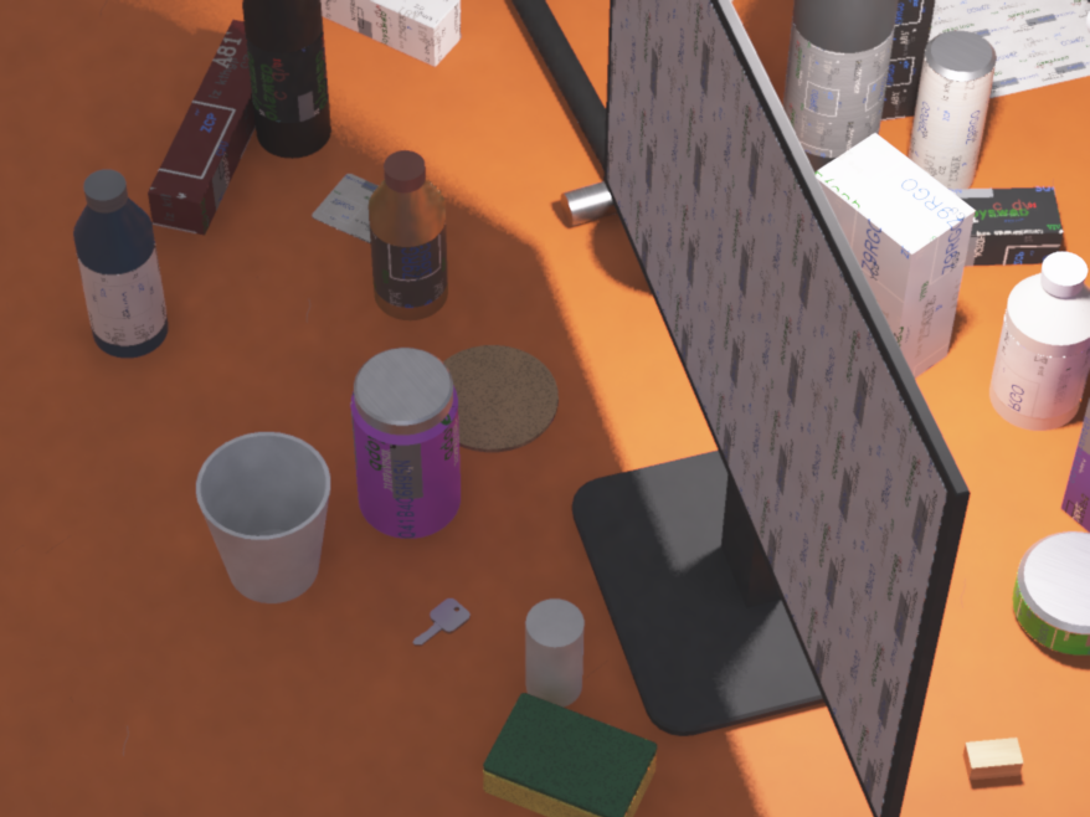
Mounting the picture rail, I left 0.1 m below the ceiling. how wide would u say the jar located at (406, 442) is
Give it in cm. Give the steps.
Depth ≈ 186.7 cm
Opposite edges: (354, 445), (458, 440)
Size in the image = √((458 − 354)² + (445 − 440)²) = 104 px
Focal length ≈ 2730 px
True size = depth × size in the image ÷ focal length = 186.7 × 104 ÷ 2730 = 7.1 cm
